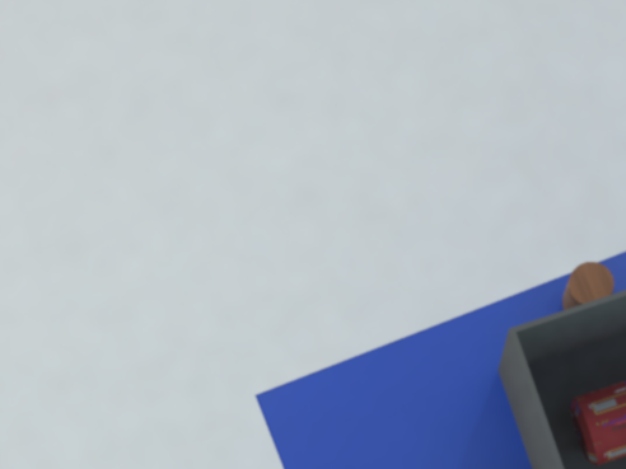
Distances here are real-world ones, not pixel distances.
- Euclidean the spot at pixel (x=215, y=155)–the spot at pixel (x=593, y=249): 0.52 m
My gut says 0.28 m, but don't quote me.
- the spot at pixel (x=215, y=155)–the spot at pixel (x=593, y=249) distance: 0.52 m
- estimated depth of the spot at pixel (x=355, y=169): 3.25 m
